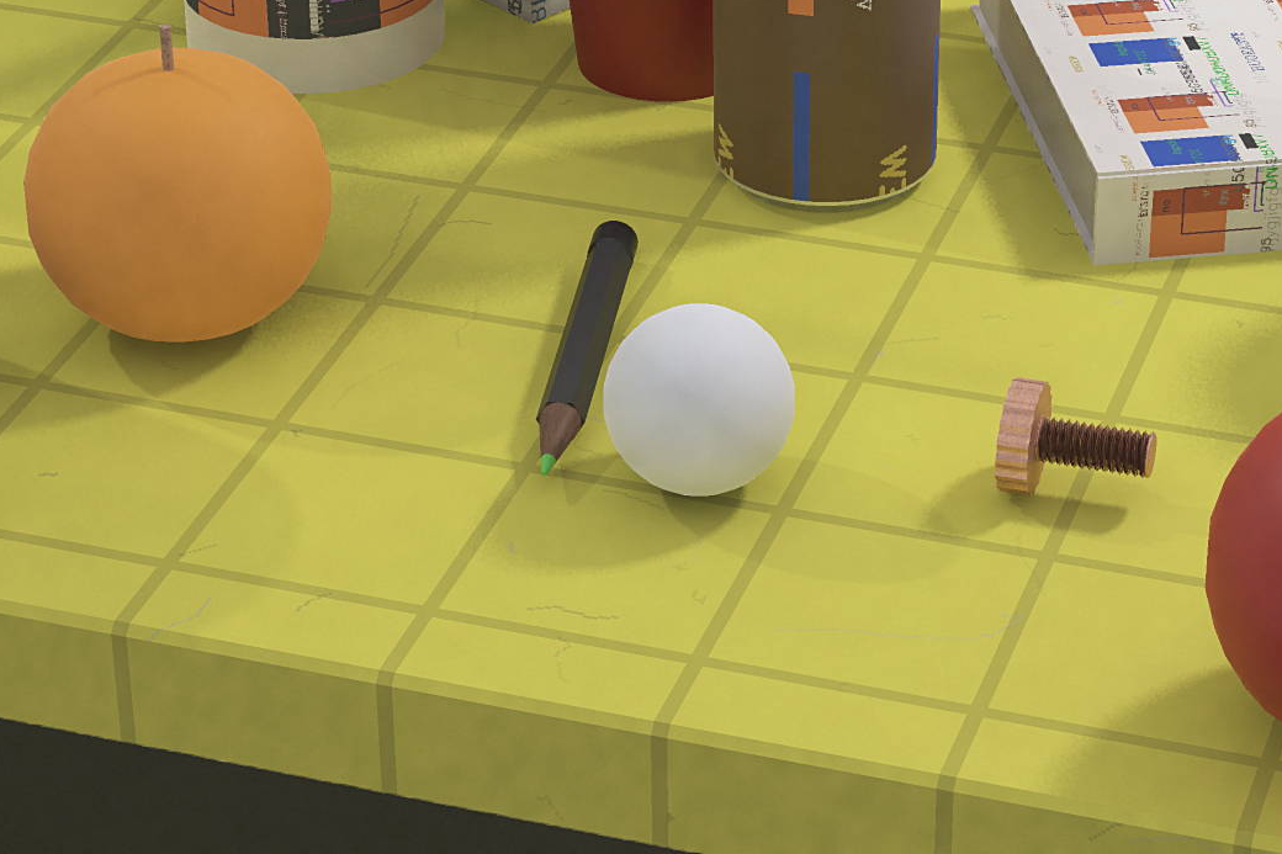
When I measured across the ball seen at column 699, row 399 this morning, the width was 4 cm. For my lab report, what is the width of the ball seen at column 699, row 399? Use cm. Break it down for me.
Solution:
Real size = 4.0 cm (given)
Answer: 4.0 cm
